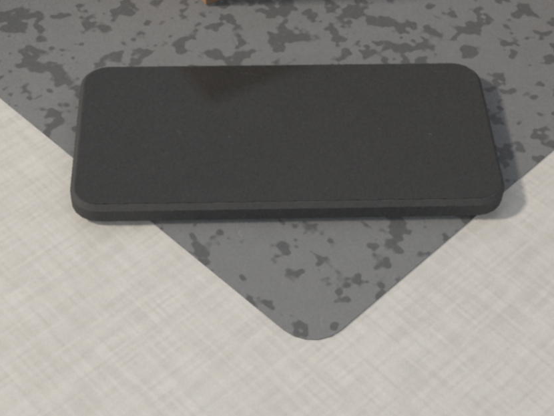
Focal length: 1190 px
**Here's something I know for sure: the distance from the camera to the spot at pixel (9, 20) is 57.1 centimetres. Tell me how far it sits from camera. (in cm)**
57.1 centimetres.

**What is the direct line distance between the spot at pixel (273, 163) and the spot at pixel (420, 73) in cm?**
8.7 centimetres.

